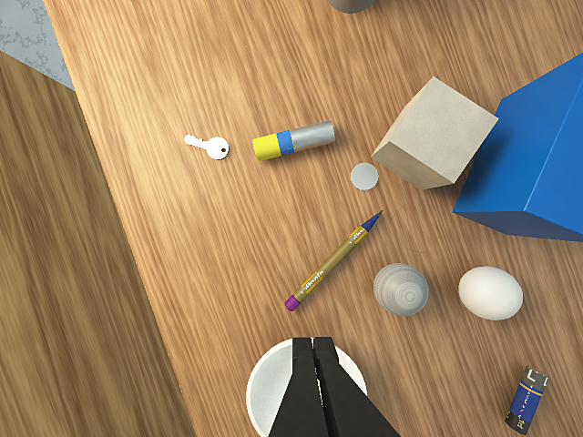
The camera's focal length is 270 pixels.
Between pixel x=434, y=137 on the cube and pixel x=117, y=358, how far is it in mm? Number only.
604
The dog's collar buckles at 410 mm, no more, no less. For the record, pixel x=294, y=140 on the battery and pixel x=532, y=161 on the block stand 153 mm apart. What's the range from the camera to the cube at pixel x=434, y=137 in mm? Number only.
179
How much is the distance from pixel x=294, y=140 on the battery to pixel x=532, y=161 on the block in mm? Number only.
153
